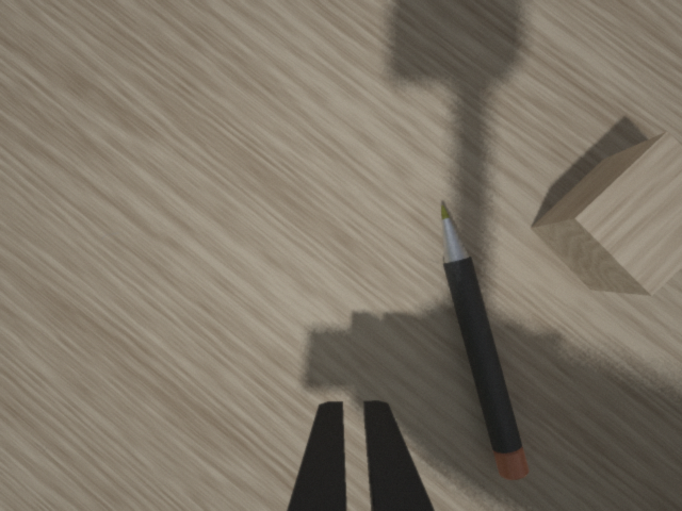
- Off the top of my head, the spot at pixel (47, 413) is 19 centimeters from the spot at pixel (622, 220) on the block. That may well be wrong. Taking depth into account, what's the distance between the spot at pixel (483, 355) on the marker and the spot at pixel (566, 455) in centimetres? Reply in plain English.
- Close to 5.8 centimeters.
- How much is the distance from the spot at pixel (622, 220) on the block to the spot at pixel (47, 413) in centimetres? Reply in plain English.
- Approximately 23.9 centimeters.
